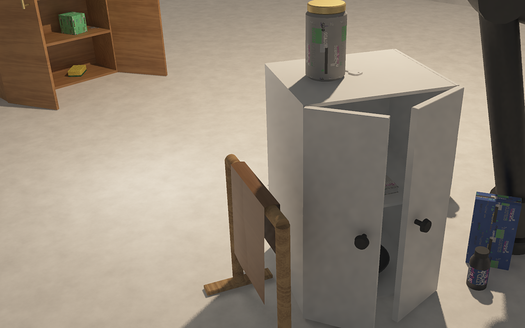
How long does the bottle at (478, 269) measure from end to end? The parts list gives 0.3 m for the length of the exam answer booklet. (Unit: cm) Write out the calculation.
Distance ≈ 127.9 cm
Edges: (475, 290), (482, 246)
Apparent size = sqrt((482 - 475)^2 + (290 - 246)^2) = 45 px
Focal length ≈ 570 px
Real size = distance * apparent size / focal length = 127.9 * 45 / 570 = 10.1 cm
